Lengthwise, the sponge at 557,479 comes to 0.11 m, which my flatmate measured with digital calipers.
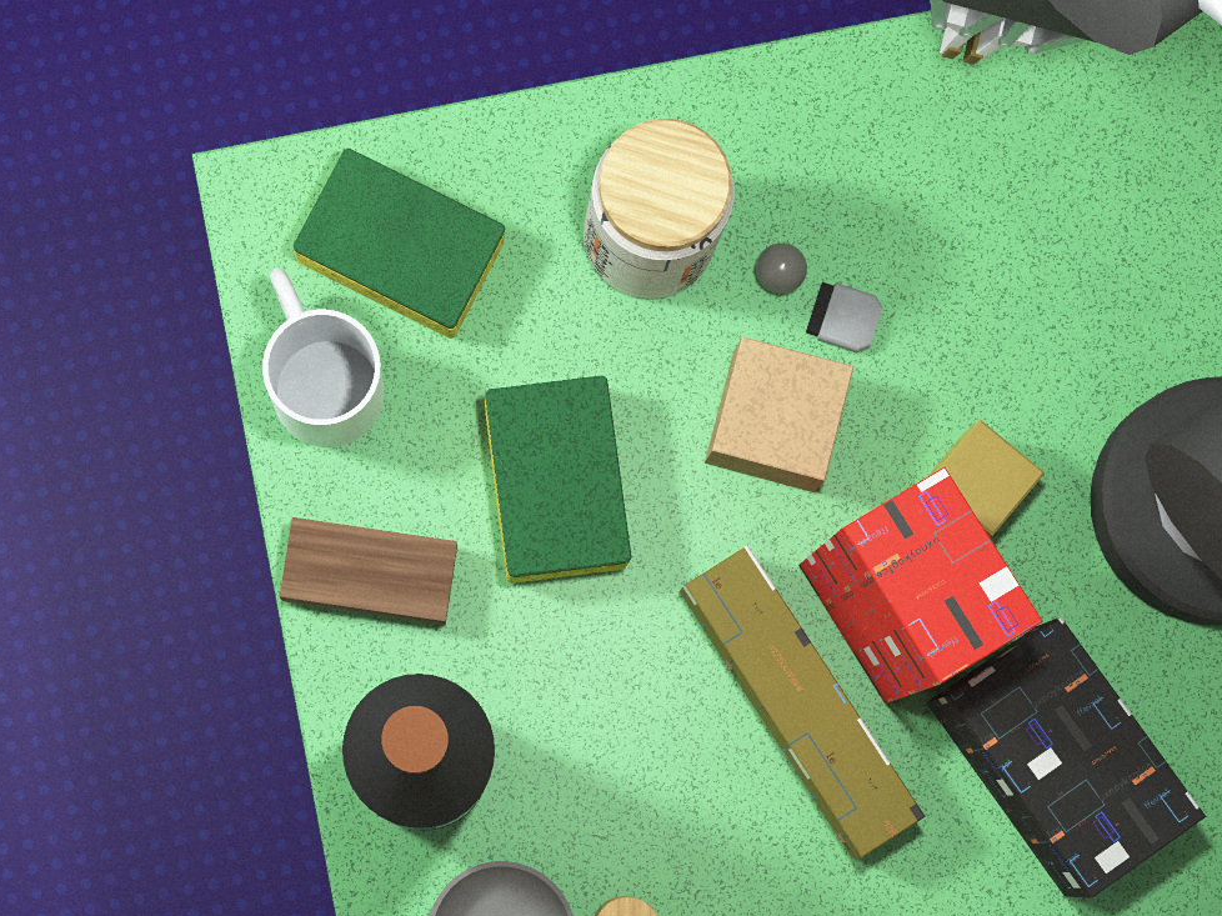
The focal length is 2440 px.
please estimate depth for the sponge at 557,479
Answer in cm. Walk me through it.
Real size = 11.0 cm (given)
Edges: (545, 383), (570, 575)
Size in the image = √((570 - 545)² + (575 - 383)²) = 194 px
Distance = focal length · real size / size in the image = 2440 · 11.0 / 194 = 138.4 cm
